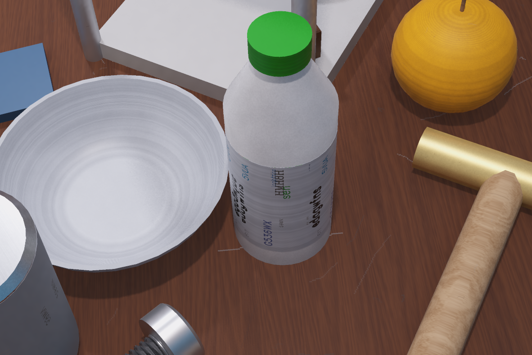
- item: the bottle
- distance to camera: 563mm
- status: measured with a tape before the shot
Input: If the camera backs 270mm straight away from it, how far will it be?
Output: That would be 833mm.
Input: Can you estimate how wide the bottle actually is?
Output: 75mm wide.
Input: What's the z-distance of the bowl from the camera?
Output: Depth: 743mm.
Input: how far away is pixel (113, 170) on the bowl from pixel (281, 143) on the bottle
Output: 223mm
